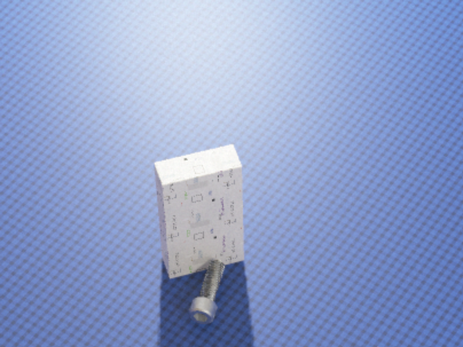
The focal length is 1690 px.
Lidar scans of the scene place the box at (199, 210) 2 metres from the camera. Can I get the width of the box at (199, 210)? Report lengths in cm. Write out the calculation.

Distance ≈ 200.0 cm (as stated)
Endpoints: (158, 215), (242, 207)
Size in pixels = √((242 - 158)² + (215 - 207)²) = 84 px
Physical size = distance · size in pixels / focal length = 200.0 · 84 / 1690 = 9.9 cm
